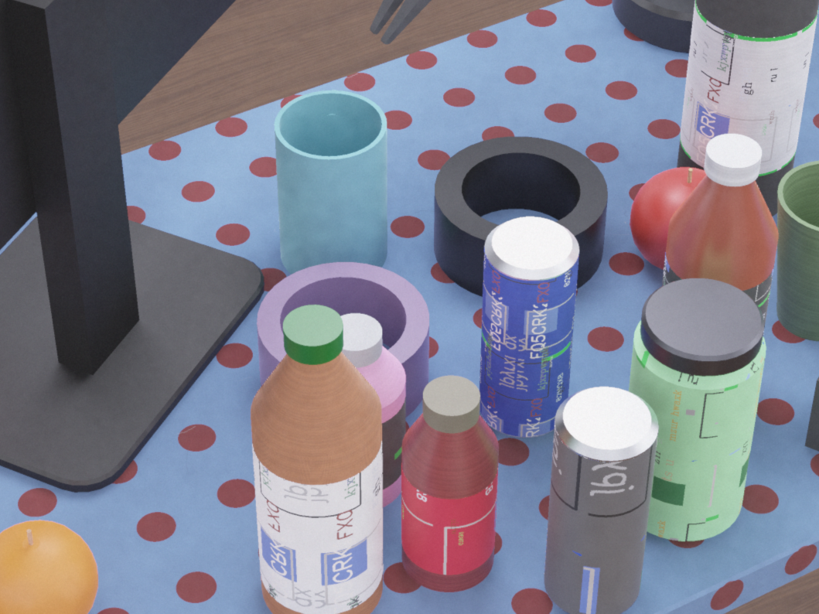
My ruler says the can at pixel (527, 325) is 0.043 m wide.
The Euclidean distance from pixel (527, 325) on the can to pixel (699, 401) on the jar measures 0.1 m.
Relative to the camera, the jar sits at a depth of 0.943 m.
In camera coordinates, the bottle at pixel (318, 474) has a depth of 0.905 m.
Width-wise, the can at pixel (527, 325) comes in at 0.043 m.
